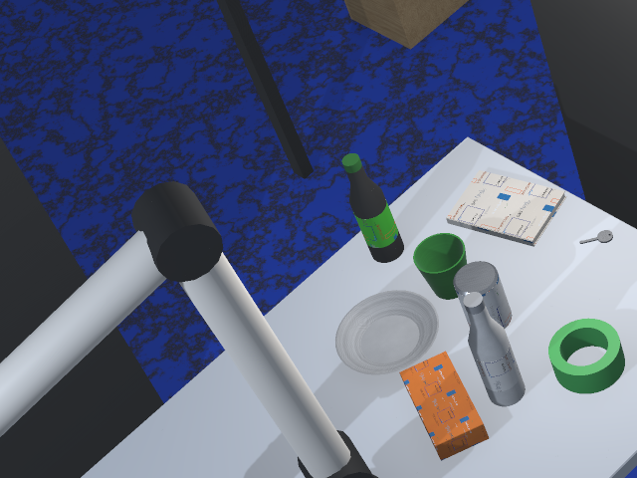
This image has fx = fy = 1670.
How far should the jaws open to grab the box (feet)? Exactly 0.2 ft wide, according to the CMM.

The answer is 0.2 ft.

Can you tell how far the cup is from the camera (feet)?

That's 6.9 ft.

